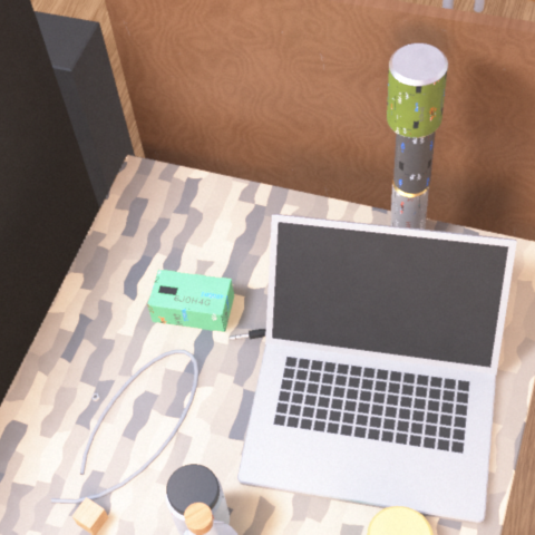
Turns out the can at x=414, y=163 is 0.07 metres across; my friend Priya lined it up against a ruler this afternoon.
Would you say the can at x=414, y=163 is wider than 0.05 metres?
yes
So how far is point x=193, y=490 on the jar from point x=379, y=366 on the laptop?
approx. 0.49 metres
